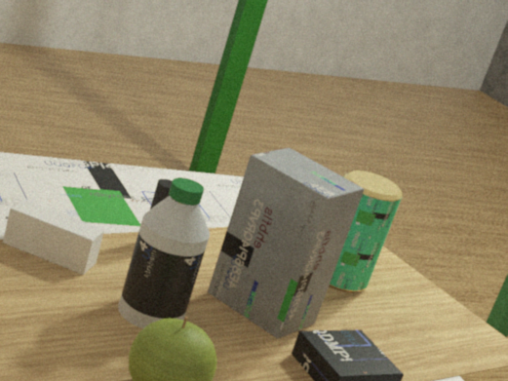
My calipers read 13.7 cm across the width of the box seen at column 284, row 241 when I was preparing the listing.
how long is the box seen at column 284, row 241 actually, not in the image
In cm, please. 20.7 cm.
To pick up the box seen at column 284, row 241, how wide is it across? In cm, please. 13.7 cm.
